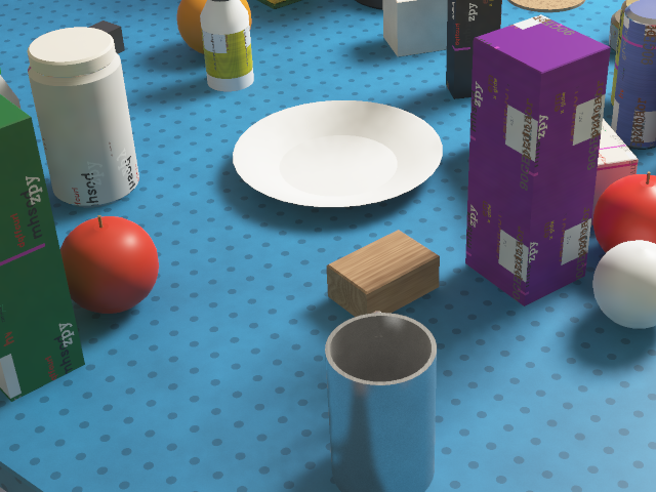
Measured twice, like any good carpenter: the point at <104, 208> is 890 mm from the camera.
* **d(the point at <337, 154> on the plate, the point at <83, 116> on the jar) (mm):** 212
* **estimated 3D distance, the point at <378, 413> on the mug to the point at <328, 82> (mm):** 522
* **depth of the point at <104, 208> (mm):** 890
